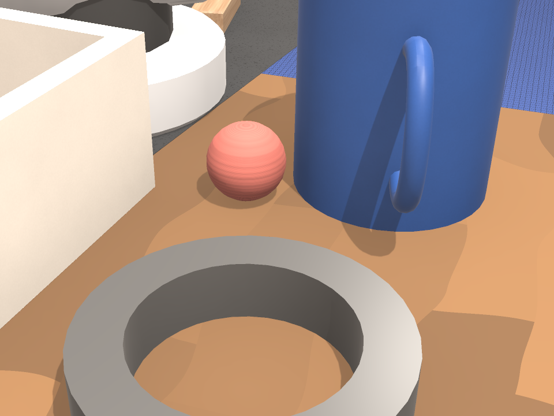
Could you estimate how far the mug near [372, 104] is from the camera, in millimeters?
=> The camera sees the mug near [372, 104] at a depth of 330 millimeters.
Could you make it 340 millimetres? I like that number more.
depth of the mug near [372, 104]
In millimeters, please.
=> In camera coordinates, the mug near [372, 104] has a depth of 330 millimeters.
